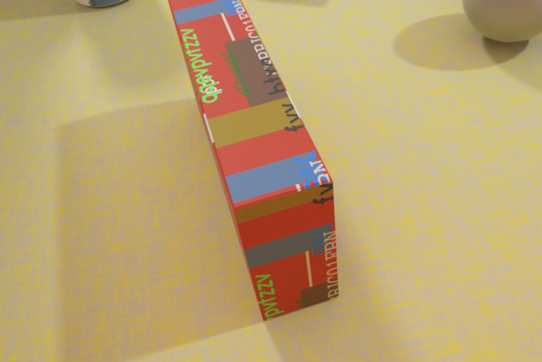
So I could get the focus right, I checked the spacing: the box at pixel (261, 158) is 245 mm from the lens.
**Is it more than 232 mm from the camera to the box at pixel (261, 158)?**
yes

